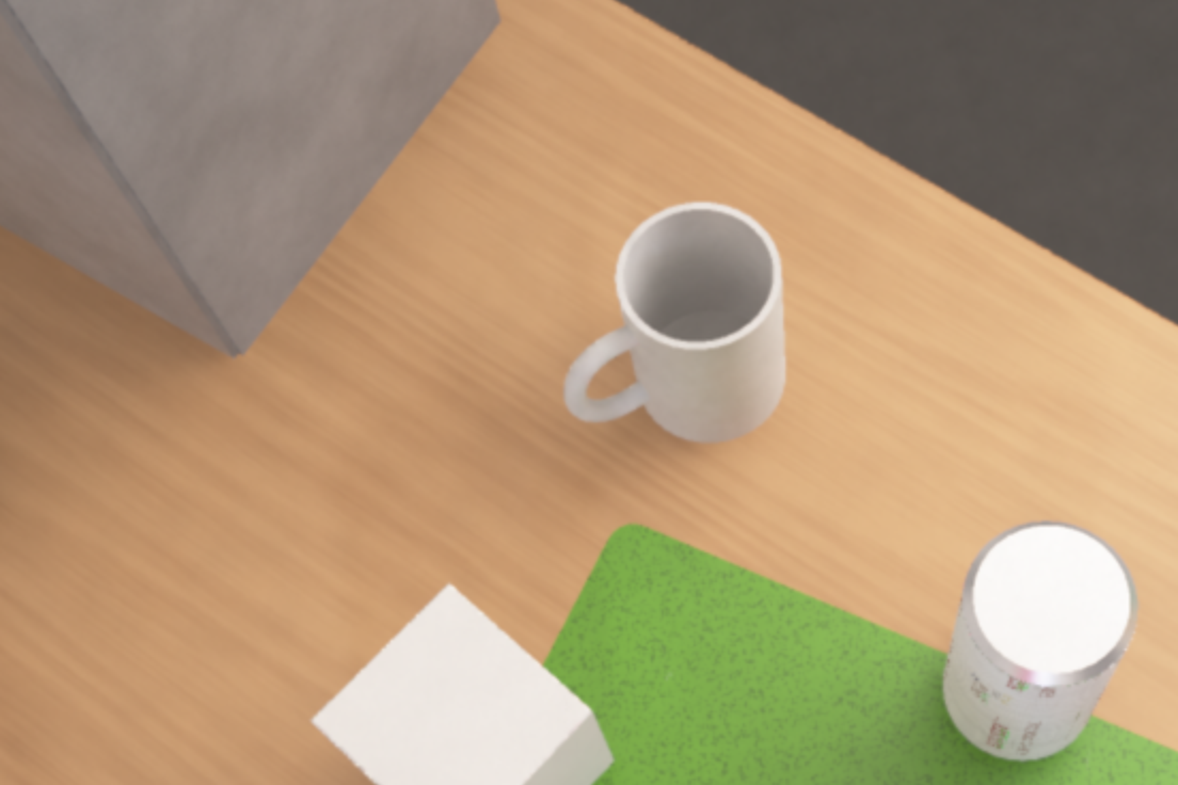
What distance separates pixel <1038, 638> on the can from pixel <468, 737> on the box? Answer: About 224 mm, straight-line.
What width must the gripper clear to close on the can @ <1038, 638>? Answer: Just about 61 mm.
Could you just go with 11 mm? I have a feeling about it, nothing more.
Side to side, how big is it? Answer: roughly 61 mm
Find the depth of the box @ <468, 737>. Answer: It's about 706 mm away.
